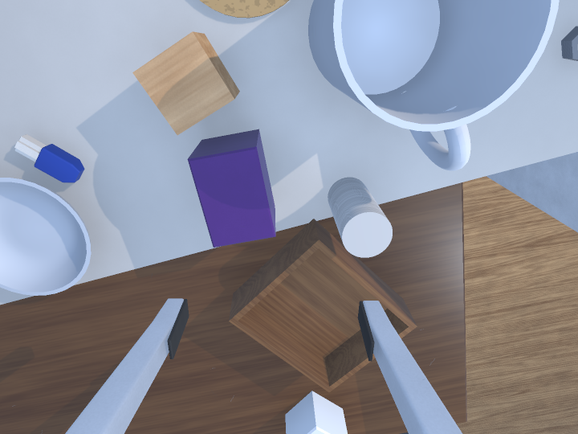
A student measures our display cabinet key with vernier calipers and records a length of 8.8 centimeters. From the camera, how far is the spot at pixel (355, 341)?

Roughly 33.3 centimeters

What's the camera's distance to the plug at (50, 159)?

Roughly 25.6 centimeters

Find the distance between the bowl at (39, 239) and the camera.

Roughly 28.9 centimeters

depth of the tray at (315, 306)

Roughly 32.6 centimeters

